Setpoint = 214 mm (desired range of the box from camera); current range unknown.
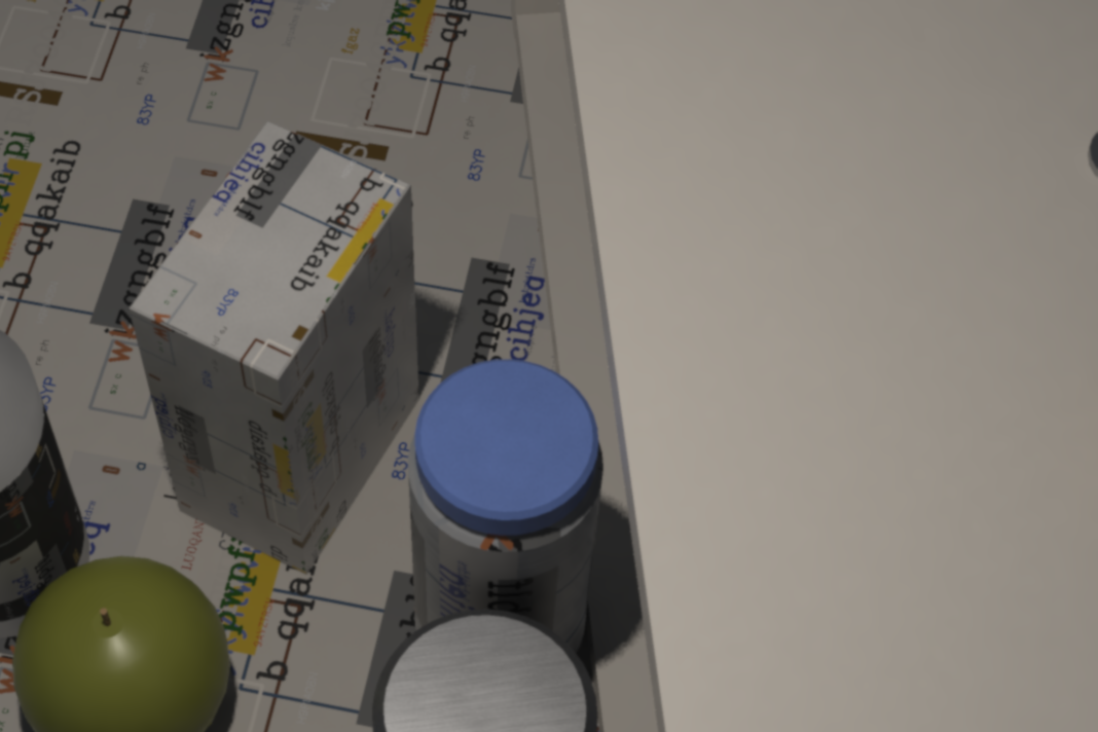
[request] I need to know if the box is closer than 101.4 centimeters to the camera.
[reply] yes
